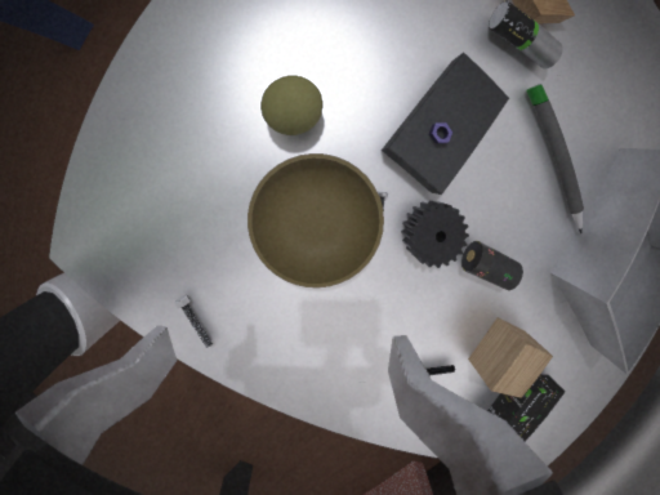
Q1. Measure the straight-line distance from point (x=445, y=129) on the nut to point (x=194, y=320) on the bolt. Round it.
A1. 24 centimeters.

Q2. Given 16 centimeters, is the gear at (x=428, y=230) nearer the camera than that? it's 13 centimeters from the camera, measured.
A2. Yes.

